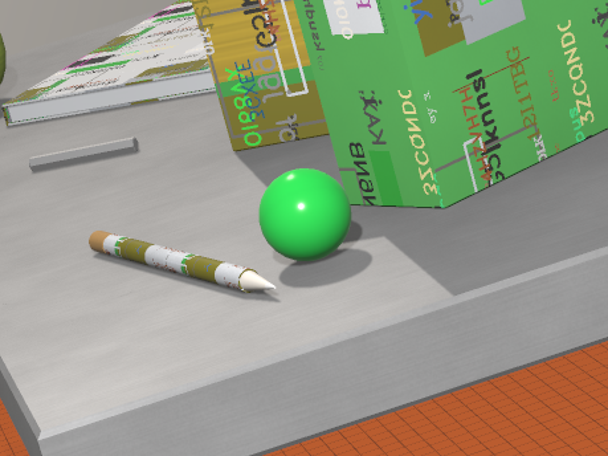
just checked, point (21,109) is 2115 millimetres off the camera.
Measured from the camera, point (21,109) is 2115 millimetres away.
